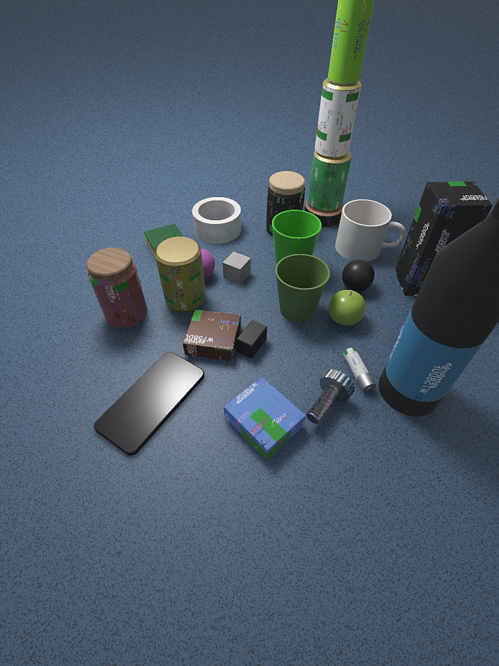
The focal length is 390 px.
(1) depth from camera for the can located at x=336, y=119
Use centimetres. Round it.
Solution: Along the camera's viewing axis, the can located at x=336, y=119 is 69 centimetres out.
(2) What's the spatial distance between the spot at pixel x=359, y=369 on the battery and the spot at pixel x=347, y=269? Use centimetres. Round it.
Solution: Measured point to point, the spot at pixel x=359, y=369 on the battery and the spot at pixel x=347, y=269 are 20 centimetres apart.
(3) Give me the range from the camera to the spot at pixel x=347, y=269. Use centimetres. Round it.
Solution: In camera coordinates, the spot at pixel x=347, y=269 has a depth of 69 centimetres.
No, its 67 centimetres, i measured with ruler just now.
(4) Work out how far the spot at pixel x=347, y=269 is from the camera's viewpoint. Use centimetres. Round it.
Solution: The range from the camera to the spot at pixel x=347, y=269 is 67 centimetres.
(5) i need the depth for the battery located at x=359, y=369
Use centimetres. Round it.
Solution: The depth of the battery located at x=359, y=369 is 56 centimetres.
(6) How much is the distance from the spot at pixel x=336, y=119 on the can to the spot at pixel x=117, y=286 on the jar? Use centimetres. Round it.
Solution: Taking depth into account, the spot at pixel x=336, y=119 on the can and the spot at pixel x=117, y=286 on the jar are 47 centimetres apart.
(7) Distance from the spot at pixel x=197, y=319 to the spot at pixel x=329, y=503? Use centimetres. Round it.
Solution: The spot at pixel x=329, y=503 and the spot at pixel x=197, y=319 are 32 centimetres apart.
